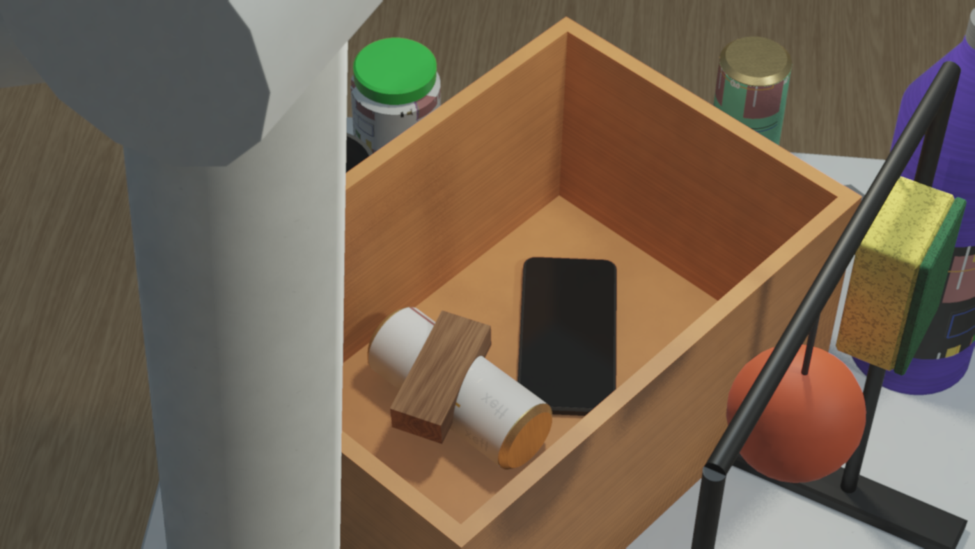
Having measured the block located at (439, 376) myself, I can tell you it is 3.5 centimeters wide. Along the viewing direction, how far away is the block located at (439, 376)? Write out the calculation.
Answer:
Physical size = 3.5 cm (given)
Edge pixels: (414, 362), (461, 386)
Size in the image = sqrt((461 - 414)^2 + (386 - 362)^2) = 53 px
Focal length: about 1960 px
Distance from the camera = focal length * physical size / size in the image = 1960 * 3.5 / 53 = 129.4 cm
